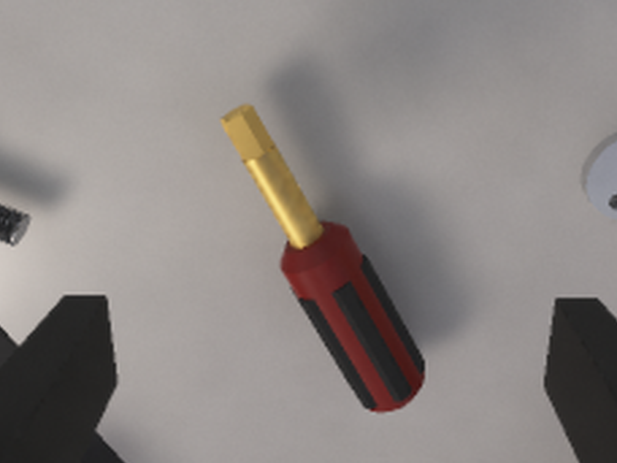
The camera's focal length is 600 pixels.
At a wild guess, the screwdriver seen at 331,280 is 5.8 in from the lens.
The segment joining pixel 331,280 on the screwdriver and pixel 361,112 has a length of 1.4 in.
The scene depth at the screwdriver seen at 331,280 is 5.2 in.
